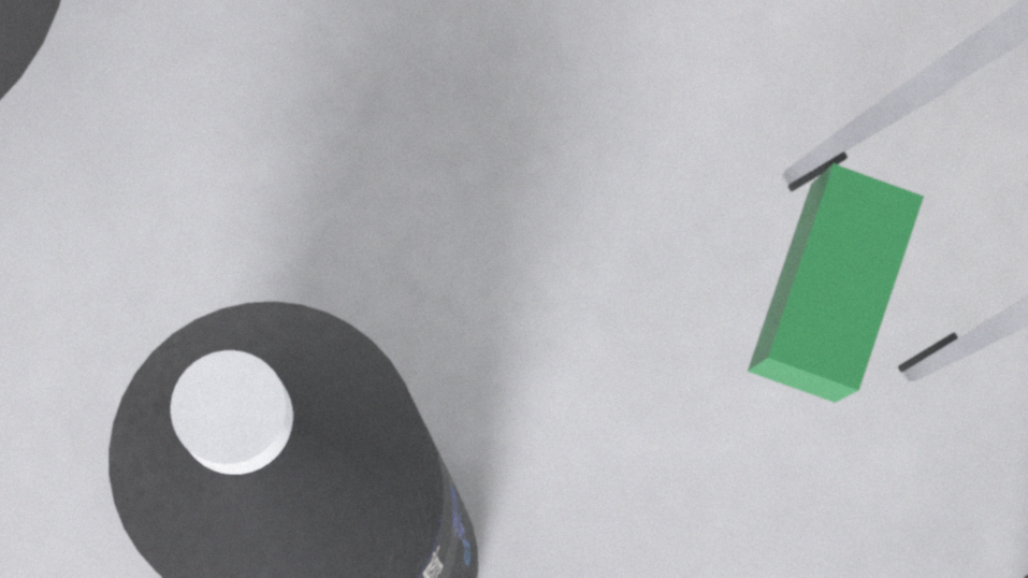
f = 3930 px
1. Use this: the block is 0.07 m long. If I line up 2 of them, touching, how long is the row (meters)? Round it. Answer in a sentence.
That would be 0.14 m.
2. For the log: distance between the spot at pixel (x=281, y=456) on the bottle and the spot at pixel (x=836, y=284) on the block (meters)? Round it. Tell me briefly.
0.22 m
